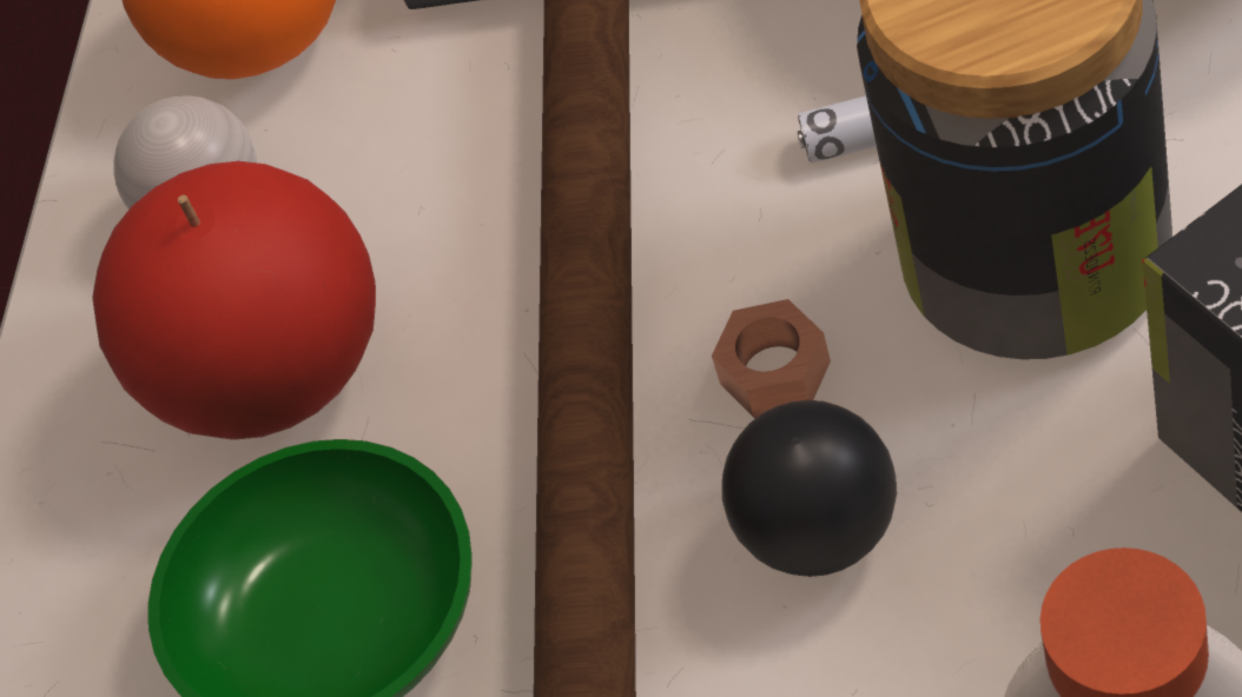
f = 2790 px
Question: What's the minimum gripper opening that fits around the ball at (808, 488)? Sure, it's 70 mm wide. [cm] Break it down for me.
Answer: Physical size: about 7.0 cm, as given
There's nothing to calculate: the width is 7.0 cm.
